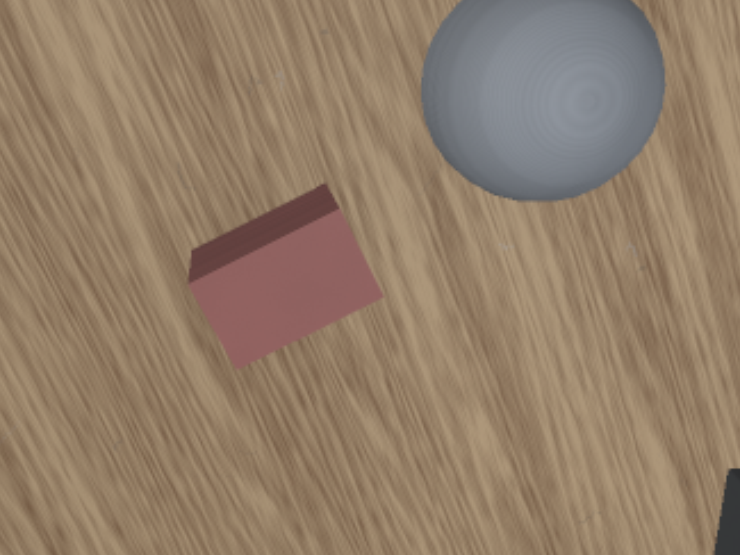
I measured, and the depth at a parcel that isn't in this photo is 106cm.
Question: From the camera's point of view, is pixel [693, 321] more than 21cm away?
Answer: Yes.

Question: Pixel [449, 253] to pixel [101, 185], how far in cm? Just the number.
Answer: 10

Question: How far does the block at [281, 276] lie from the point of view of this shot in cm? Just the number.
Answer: 21

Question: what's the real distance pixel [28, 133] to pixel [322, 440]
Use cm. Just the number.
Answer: 13

